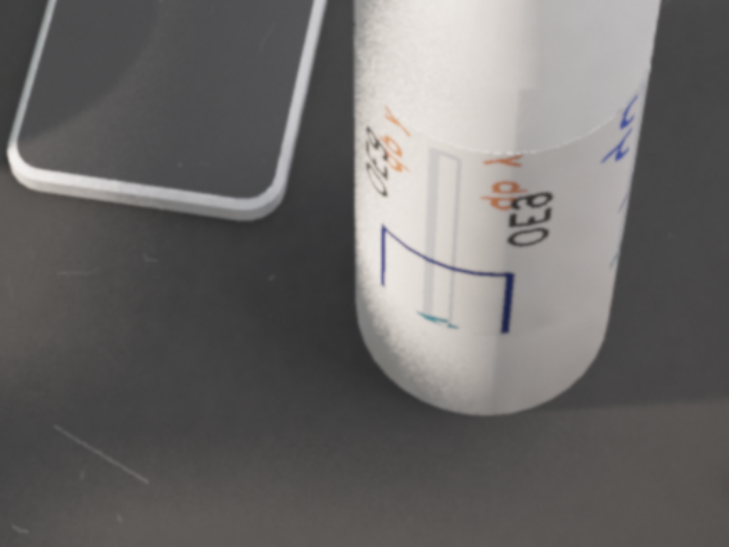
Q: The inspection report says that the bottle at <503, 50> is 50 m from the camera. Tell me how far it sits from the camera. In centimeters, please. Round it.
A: About 50 centimetres, going by the photo. Is 50 m a typo?
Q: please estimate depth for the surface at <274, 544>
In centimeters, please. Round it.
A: 61 centimetres
